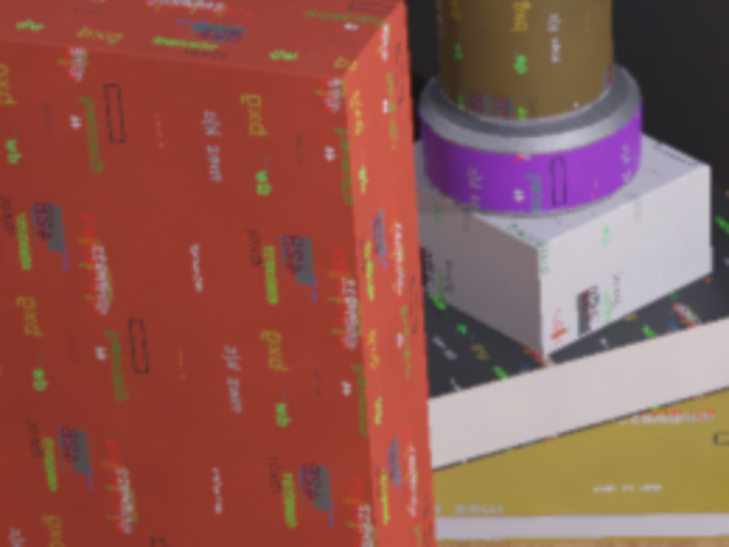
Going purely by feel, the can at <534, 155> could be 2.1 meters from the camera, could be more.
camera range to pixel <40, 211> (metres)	1.3
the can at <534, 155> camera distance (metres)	1.5
